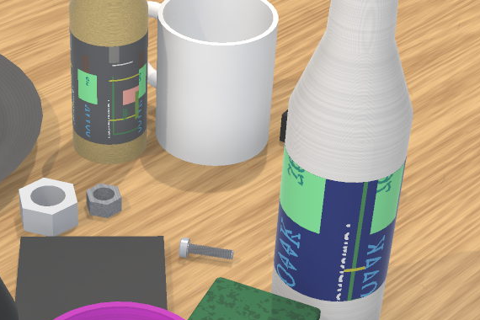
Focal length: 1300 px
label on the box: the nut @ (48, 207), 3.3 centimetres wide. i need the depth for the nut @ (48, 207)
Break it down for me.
Actual size ≈ 3.3 cm (given)
Endpoints: (20, 209), (77, 205)
Size in pixels = √((77 − 20)² + (209 − 205)²) = 57 px
Depth = focal length × actual size ÷ size in pixels = 1300 × 3.3 ÷ 57 = 75.3 cm
